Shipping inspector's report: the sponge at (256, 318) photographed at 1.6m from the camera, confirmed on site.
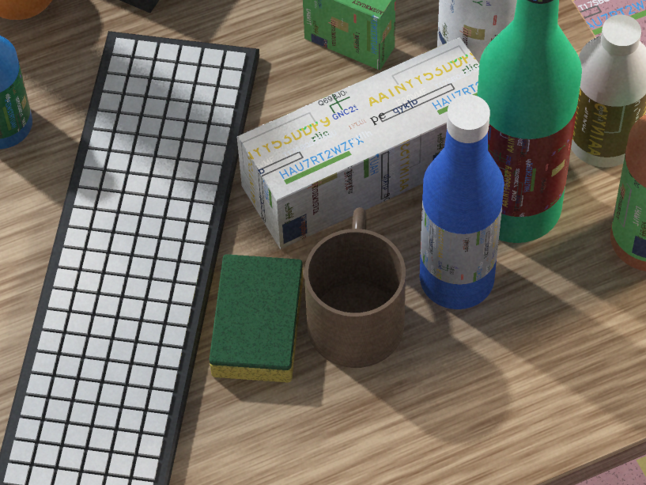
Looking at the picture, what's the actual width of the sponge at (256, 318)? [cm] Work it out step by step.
Distance from the camera ≈ 160.0 cm (your figure)
Edges: (215, 313), (297, 322)
Size in the image = √((297 - 215)² + (322 - 313)²) = 82 px
Focal length ≈ 2110 px
Physical size = distance from the camera · size in the image / focal length = 160.0 · 82 / 2110 = 6.2 cm
